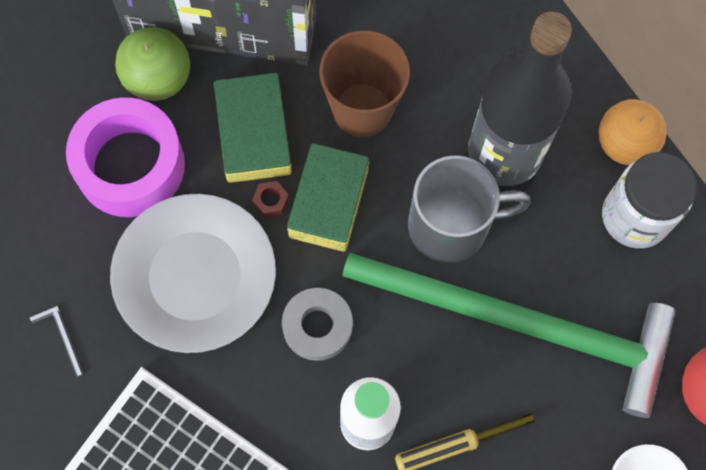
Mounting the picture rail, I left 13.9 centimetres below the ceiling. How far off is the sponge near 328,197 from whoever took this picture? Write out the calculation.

Physical size ≈ 6.3 cm
Edge pixels: (298, 188), (358, 205)
Size in pixels = √((358 − 298)² + (205 − 188)²) = 62 px
Focal length ≈ 1120 px
Depth = focal length × physical size / size in pixels = 1120 × 6.3 / 62 = 113.8 cm
